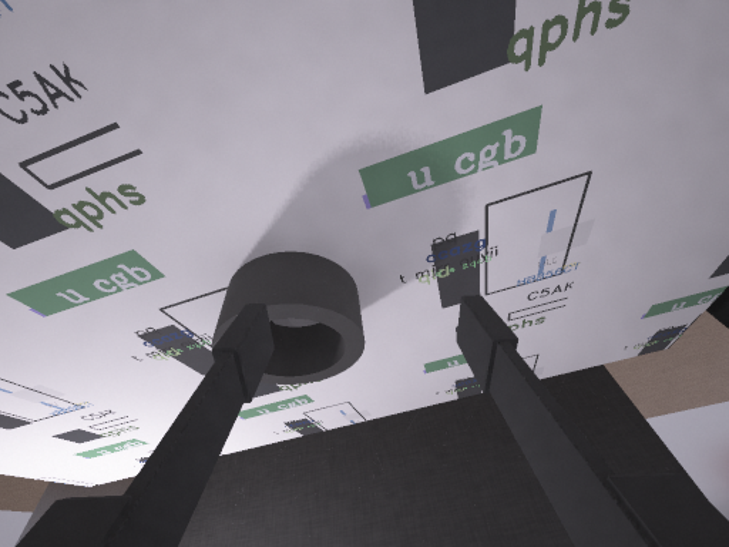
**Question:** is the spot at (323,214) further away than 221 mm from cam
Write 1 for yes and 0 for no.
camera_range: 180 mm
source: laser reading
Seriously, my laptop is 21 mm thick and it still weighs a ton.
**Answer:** 0

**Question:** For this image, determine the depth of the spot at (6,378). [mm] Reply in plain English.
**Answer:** The range from the camera to the spot at (6,378) is 259 mm.

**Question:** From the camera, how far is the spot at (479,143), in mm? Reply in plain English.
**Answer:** The scene depth at the spot at (479,143) is 160 mm.

